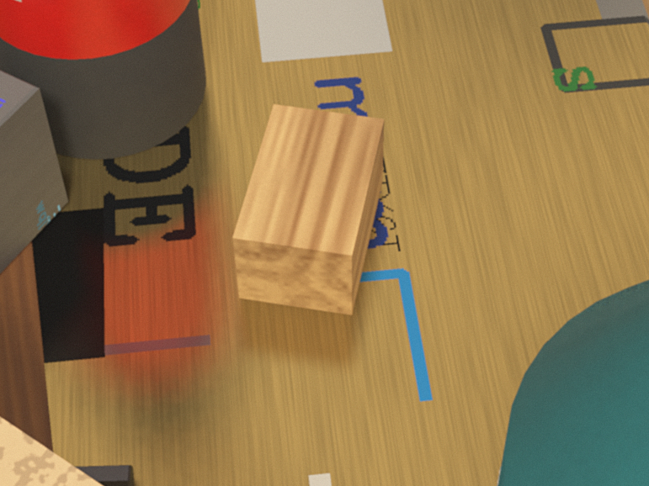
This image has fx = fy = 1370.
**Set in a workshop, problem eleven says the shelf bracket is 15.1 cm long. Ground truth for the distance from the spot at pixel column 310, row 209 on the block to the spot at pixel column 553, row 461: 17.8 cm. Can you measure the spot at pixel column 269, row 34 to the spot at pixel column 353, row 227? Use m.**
Straight line: 0.105 metres.

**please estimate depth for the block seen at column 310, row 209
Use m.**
It's 0.352 metres away.

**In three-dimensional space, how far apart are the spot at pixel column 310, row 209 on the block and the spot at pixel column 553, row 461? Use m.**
No need to estimate: it's 0.178 metres.

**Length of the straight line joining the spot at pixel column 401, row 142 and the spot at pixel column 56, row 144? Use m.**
I get 0.1 metres.

